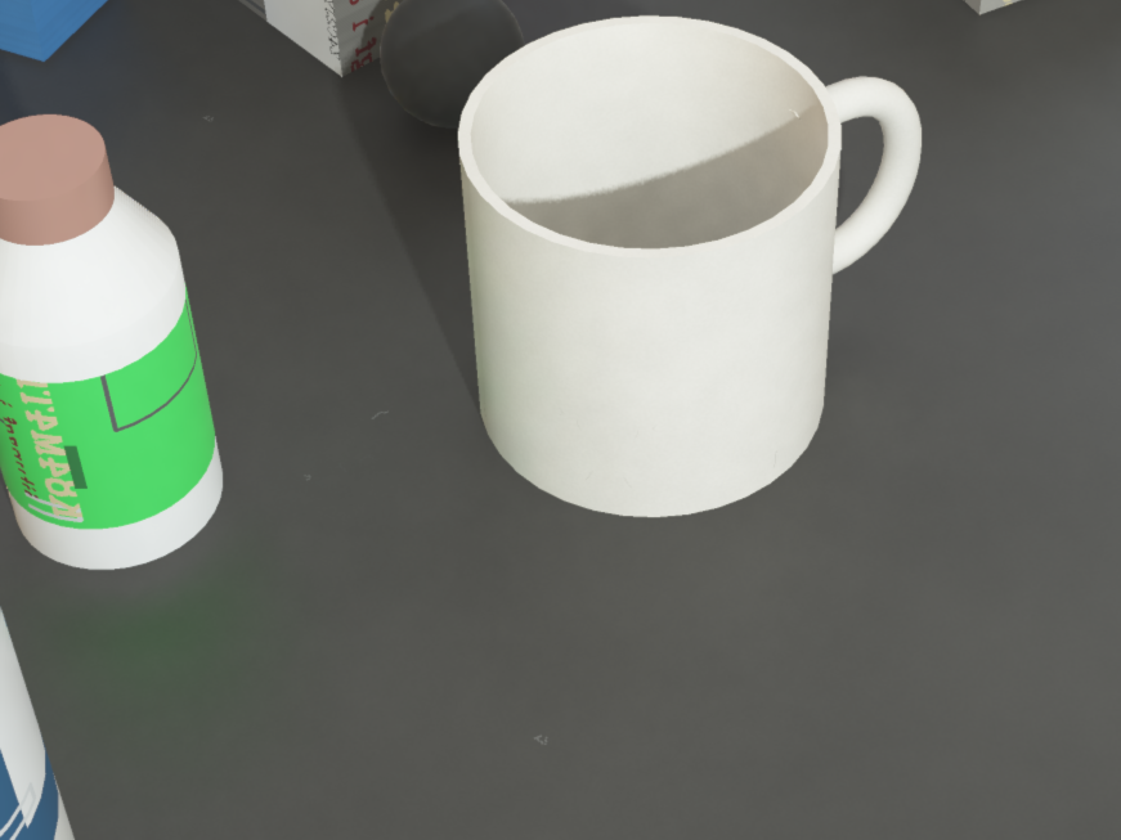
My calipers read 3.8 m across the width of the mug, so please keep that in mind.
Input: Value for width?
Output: That 3.8 m doesn't fit this picture. I'd estimate 3.8 in.
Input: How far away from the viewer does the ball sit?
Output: Approx. 26 in.
